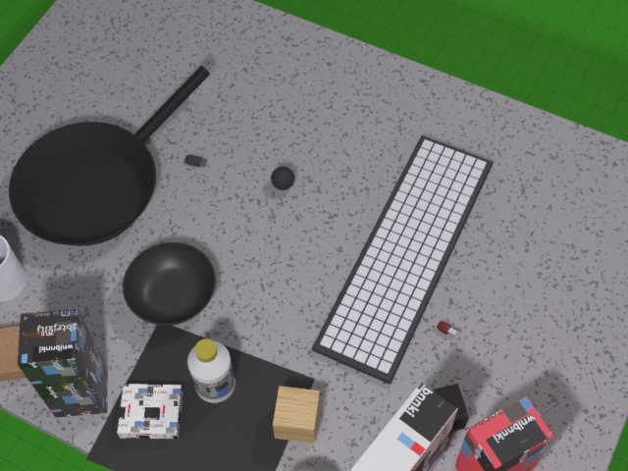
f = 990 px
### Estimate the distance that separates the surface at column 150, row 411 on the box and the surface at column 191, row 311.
0.17 meters

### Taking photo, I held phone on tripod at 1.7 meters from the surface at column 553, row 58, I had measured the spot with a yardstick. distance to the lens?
1.7 meters

